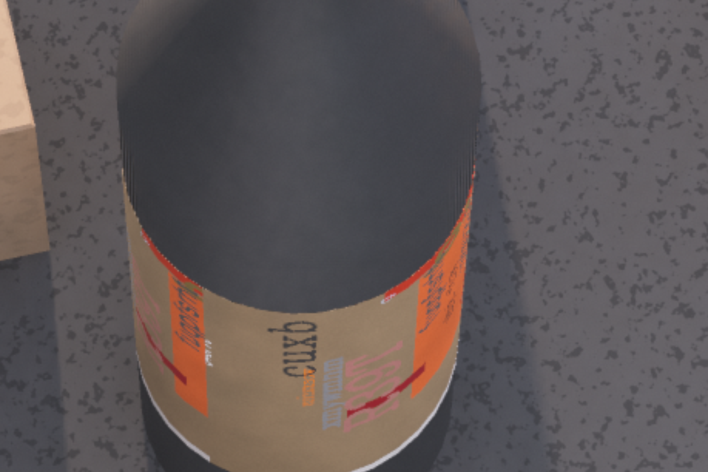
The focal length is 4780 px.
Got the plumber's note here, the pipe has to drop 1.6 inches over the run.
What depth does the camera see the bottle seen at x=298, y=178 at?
Around 37.9 inches.
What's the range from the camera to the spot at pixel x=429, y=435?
Around 44.5 inches.
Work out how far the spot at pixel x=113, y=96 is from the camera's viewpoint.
Around 47 inches.
